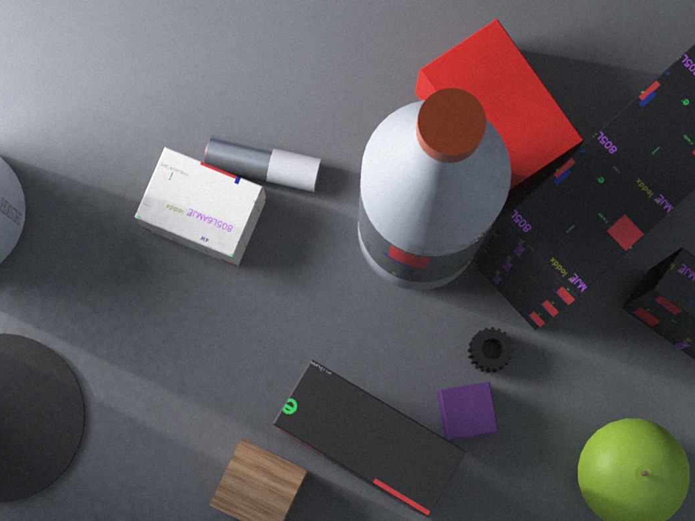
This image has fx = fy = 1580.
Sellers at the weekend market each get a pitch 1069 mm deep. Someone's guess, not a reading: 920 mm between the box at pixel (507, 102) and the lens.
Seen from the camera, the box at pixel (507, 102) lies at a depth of 939 mm.
